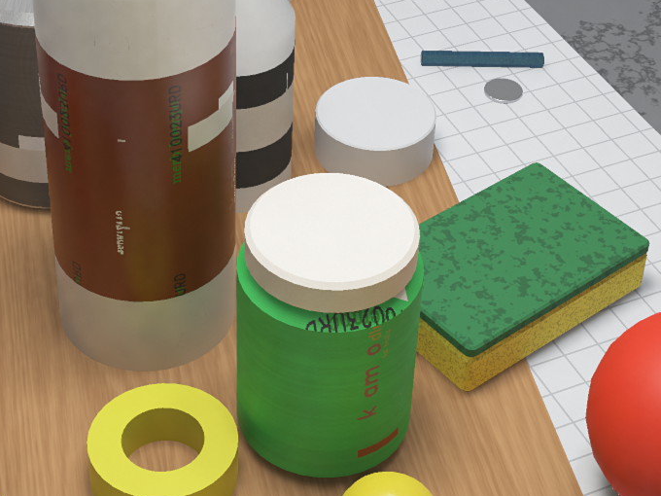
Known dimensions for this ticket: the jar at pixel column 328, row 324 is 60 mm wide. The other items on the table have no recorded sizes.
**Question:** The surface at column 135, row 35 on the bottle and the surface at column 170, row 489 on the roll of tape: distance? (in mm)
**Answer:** 150 mm

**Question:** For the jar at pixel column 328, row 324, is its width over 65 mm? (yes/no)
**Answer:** No

